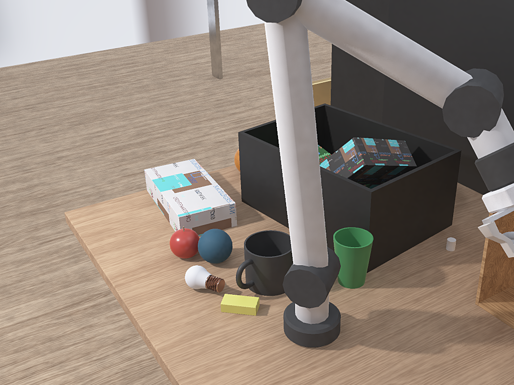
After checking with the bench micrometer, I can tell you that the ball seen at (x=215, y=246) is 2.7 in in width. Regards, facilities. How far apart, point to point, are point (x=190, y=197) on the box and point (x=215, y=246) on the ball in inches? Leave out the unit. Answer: 8.3
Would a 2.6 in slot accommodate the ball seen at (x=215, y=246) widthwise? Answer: no
